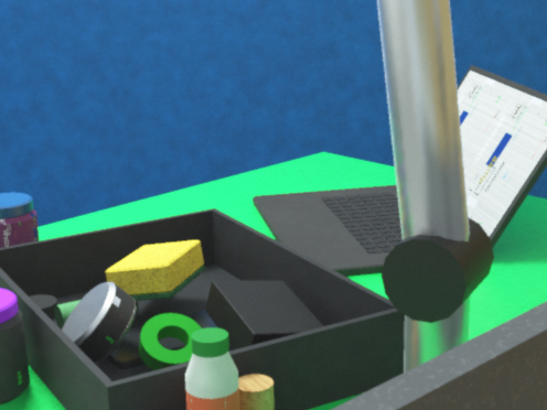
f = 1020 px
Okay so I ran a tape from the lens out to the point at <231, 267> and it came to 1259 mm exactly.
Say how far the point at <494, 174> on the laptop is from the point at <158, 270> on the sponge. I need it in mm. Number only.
510
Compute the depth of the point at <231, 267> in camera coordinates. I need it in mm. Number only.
1259
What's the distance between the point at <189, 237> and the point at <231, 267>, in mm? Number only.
65
